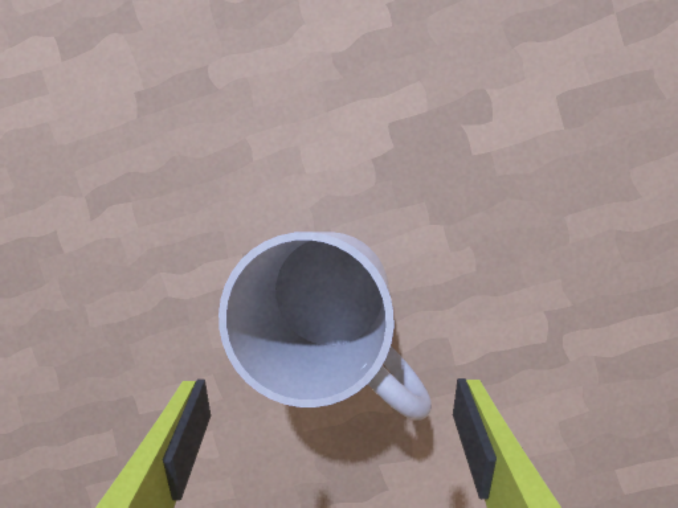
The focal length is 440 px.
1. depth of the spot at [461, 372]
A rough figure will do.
0.25 m
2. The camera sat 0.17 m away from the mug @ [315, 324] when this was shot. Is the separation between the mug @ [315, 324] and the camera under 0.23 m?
yes
